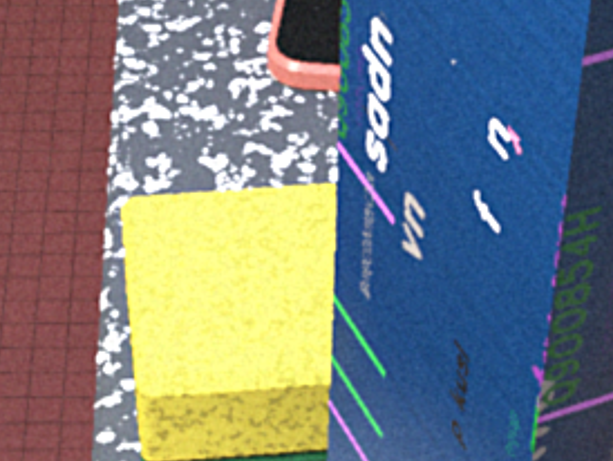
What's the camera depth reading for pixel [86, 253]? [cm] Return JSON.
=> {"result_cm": 144.1}
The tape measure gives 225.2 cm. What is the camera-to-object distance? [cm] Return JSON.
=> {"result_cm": 225.2}
